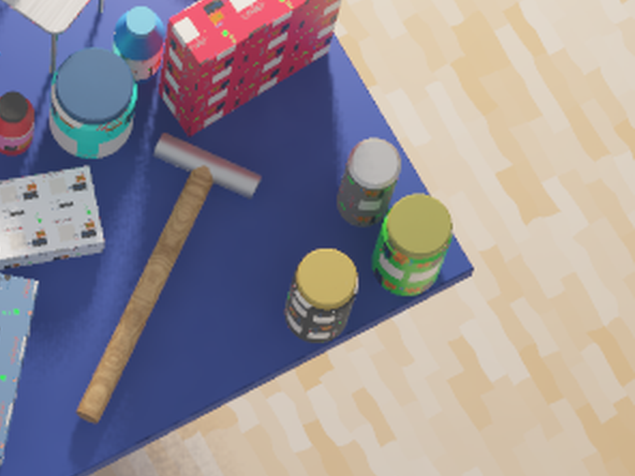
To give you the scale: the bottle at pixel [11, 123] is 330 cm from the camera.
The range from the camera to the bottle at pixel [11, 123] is 330 cm.
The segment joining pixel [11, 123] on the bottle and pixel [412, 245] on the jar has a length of 34 cm.
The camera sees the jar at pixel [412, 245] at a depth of 322 cm.
